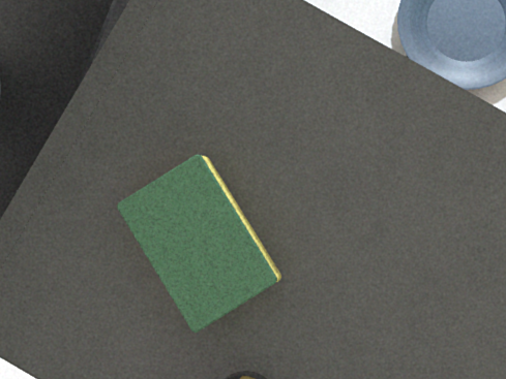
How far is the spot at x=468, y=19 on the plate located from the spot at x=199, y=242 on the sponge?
64.6 centimeters
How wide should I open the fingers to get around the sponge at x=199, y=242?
6.6 centimeters
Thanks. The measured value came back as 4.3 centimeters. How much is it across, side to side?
4.3 centimeters
